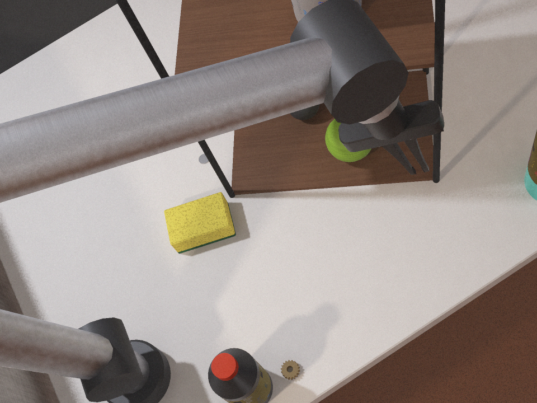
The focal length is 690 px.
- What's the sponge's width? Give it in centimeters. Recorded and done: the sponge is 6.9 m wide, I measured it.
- 6.9 m can't be right. It looks like about 6.9cm.
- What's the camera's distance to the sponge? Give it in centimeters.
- It's 102cm away.
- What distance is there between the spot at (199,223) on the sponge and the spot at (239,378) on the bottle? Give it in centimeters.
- approx 27.2cm
